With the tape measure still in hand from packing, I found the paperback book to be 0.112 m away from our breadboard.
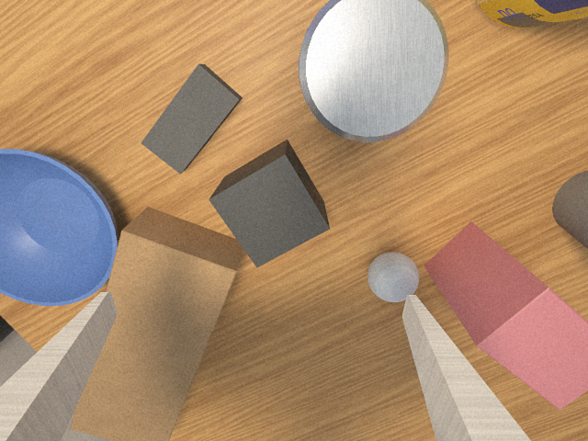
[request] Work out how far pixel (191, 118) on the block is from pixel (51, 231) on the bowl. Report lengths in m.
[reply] 0.144 m.
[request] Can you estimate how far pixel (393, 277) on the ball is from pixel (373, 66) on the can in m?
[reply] 0.137 m.
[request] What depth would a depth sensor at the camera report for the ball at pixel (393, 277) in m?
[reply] 0.261 m.
